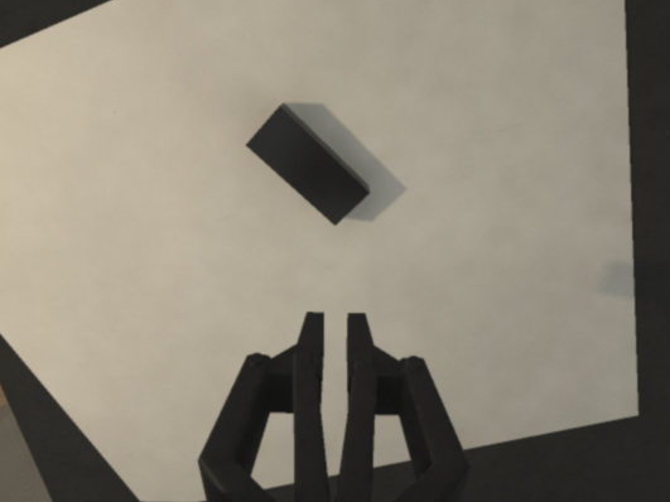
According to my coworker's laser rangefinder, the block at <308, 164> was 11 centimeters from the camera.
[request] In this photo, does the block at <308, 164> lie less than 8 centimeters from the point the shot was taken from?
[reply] no
